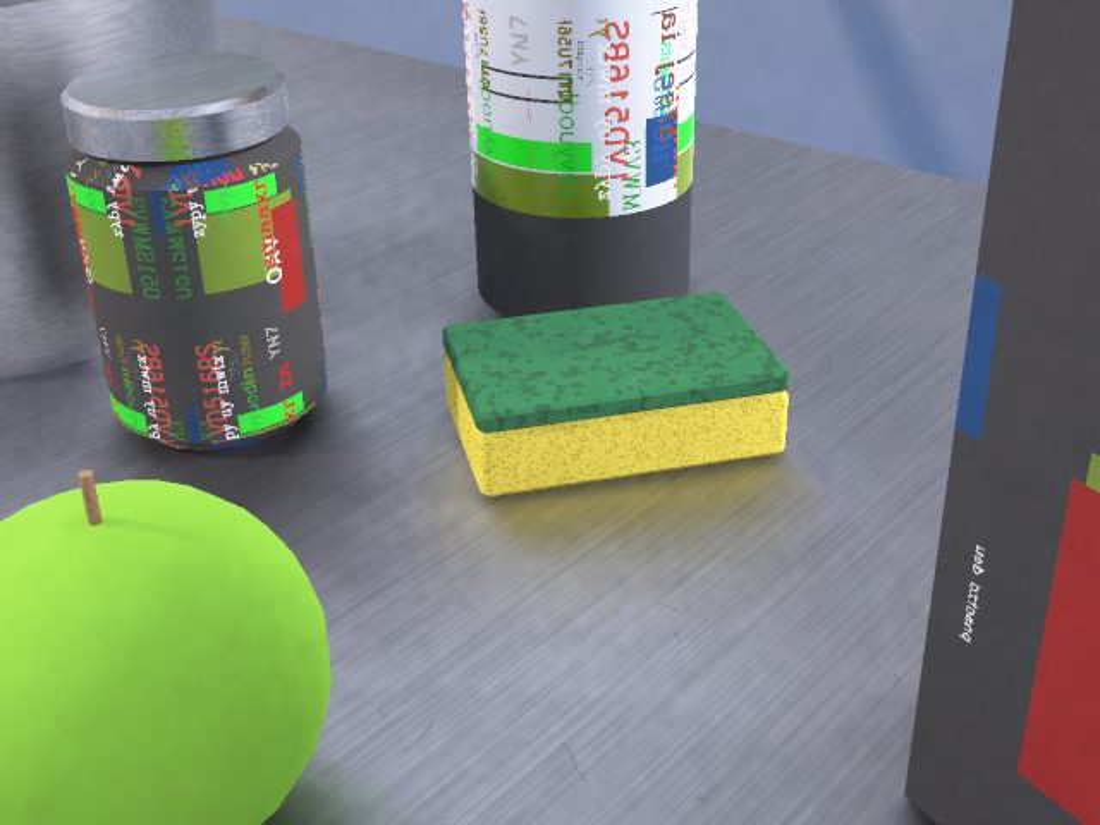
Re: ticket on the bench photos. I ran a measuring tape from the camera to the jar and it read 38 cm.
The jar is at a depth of 38 cm.
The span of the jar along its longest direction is 11.4 cm.
